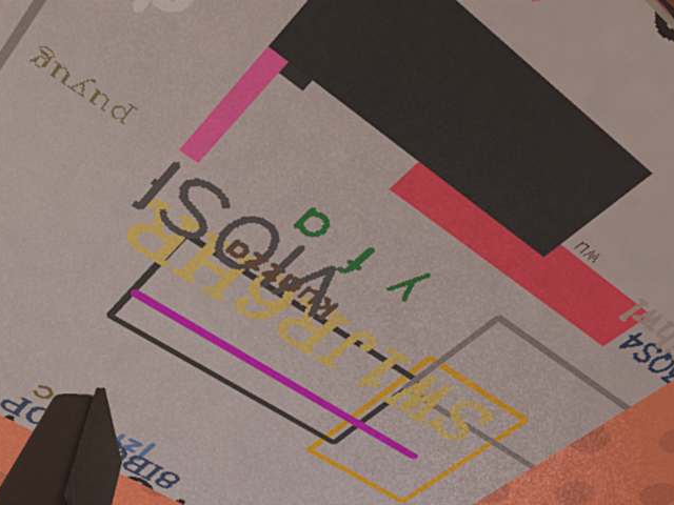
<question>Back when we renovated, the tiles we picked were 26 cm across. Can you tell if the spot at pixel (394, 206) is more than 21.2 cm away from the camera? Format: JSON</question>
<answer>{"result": false}</answer>
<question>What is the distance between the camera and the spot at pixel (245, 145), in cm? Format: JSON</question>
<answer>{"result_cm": 16.6}</answer>
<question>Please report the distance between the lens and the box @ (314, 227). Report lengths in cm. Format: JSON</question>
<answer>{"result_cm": 17.7}</answer>
